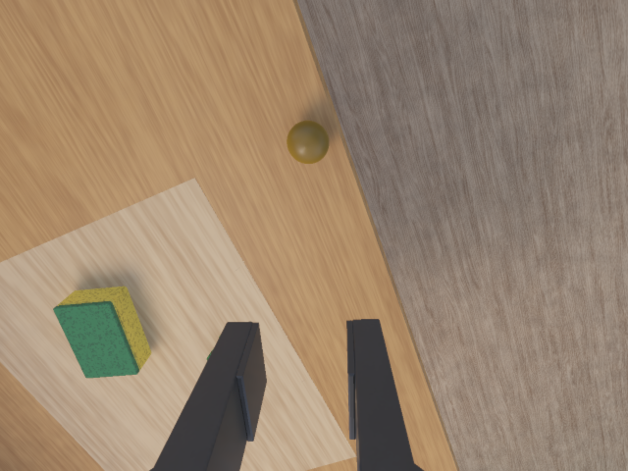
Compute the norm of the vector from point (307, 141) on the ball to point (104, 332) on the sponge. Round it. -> Estimated: 31 cm.
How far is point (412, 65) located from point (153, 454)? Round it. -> ~109 cm
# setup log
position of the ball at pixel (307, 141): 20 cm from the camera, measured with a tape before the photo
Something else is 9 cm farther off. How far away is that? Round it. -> Going by the figure you gave, it's 29 cm.
